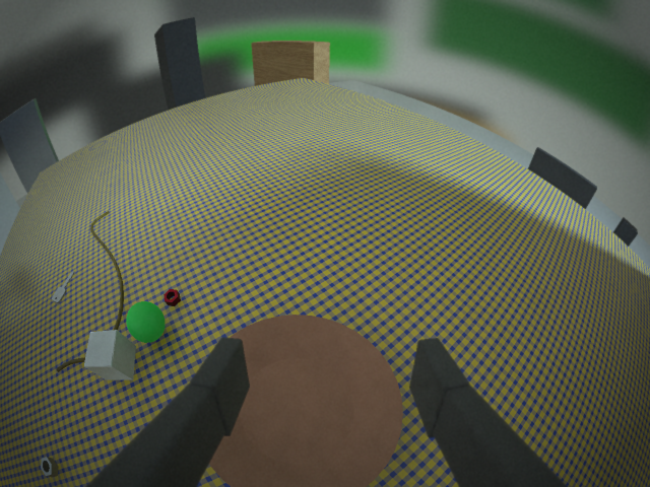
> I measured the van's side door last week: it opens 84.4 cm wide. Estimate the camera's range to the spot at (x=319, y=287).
26.8 cm
